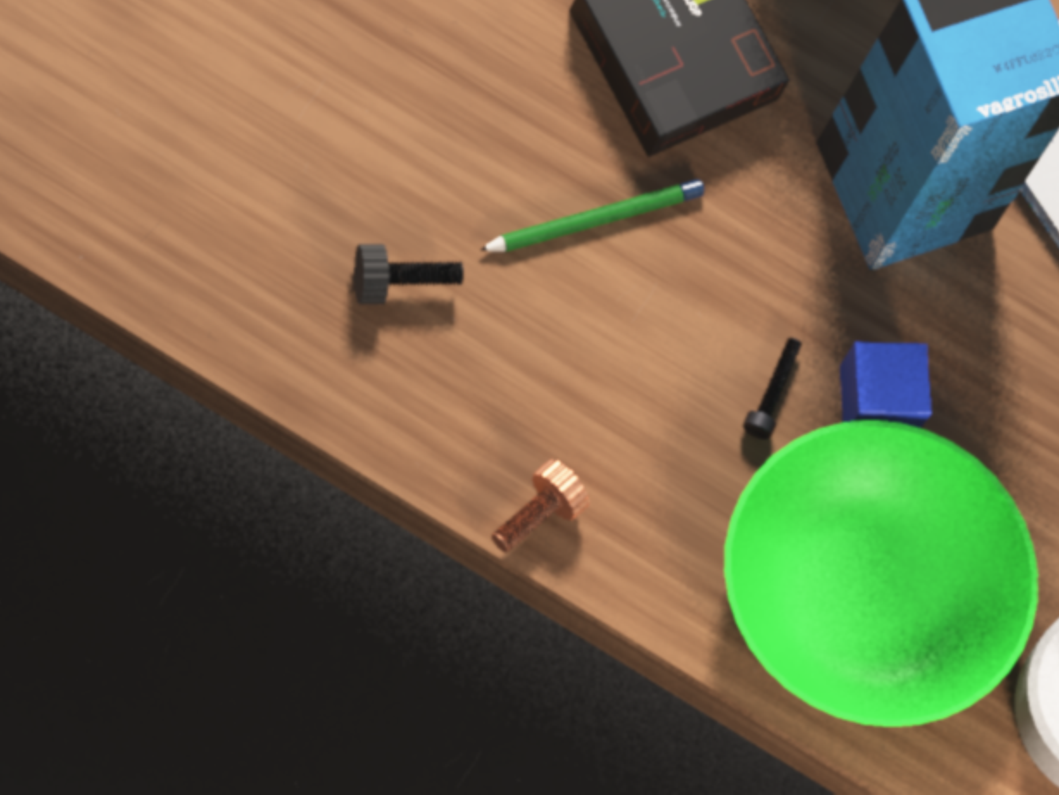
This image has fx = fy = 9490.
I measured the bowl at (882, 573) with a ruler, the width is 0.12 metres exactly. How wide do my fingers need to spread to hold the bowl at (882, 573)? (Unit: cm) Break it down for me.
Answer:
Real size ≈ 12.0 cm (given)
Answer: 12.0 cm
